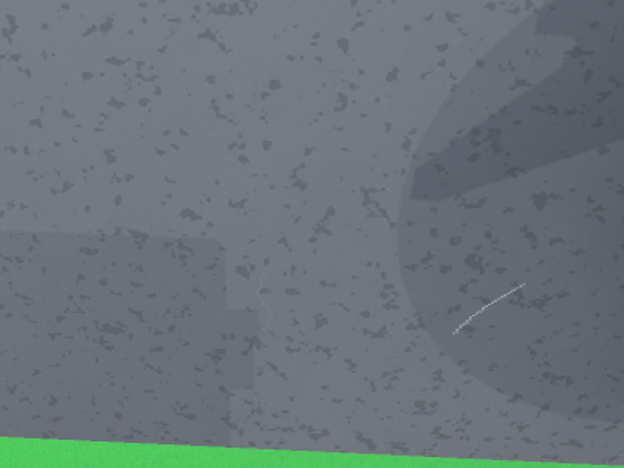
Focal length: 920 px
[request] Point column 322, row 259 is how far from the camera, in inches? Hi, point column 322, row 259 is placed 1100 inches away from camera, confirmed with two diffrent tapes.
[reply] Roughly 5.6 inches. The 1100 inches figure must have the wrong number or unit.
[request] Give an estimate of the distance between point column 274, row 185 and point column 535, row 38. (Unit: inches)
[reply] ~1.6 inches
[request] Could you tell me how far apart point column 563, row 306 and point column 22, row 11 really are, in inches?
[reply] ~3.6 inches
